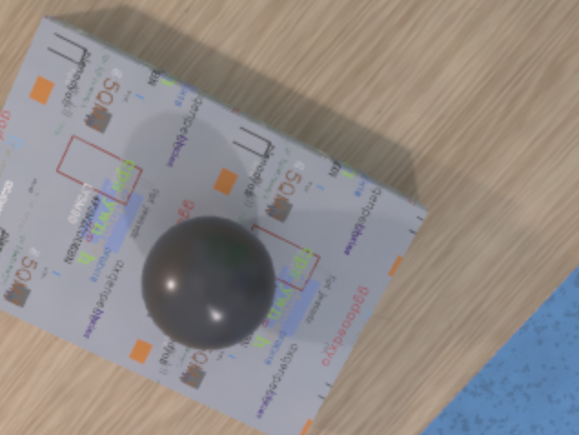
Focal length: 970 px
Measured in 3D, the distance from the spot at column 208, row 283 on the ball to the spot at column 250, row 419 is 11 centimetres.
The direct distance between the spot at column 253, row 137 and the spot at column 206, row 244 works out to 7 centimetres.
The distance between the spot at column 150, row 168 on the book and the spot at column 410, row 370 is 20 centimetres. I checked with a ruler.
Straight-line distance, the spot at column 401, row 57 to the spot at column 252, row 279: 16 centimetres.
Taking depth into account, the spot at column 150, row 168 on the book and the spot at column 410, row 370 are 20 centimetres apart.
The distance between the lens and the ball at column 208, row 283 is 47 centimetres.
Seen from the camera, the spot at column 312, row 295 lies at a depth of 54 centimetres.
